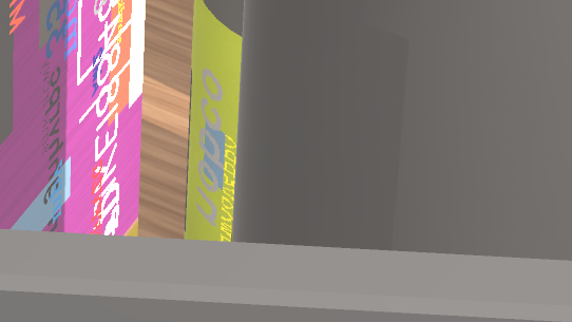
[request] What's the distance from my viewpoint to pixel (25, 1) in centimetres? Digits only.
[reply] 82.8
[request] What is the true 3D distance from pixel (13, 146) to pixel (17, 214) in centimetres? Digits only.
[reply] 2
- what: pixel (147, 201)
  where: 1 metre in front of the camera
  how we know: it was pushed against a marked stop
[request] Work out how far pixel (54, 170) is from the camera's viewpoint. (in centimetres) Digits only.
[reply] 86
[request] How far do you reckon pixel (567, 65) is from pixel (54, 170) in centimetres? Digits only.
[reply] 20.3
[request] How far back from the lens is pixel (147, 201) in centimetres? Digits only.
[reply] 100
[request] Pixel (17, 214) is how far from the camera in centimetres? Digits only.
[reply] 84.9
